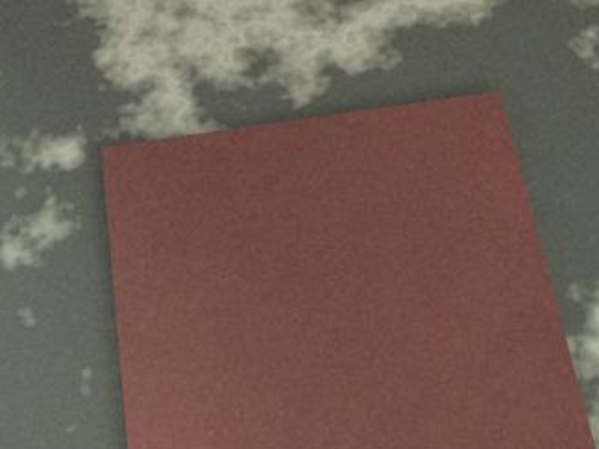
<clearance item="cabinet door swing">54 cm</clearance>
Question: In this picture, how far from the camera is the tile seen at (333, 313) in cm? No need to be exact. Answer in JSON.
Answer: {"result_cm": 27}

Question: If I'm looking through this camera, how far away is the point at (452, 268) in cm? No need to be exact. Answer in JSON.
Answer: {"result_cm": 27}

